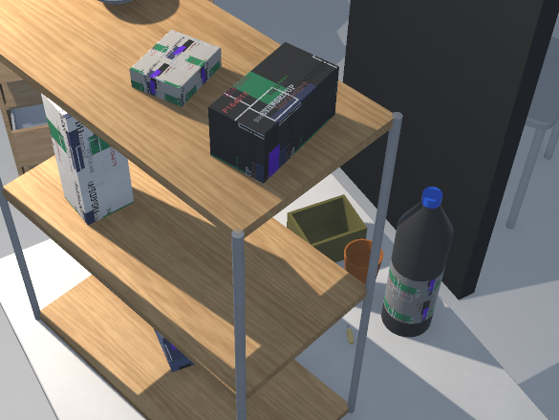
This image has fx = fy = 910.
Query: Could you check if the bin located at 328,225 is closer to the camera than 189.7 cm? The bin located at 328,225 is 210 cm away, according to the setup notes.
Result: No
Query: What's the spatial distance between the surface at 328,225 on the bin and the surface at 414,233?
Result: Approx. 43.2 cm
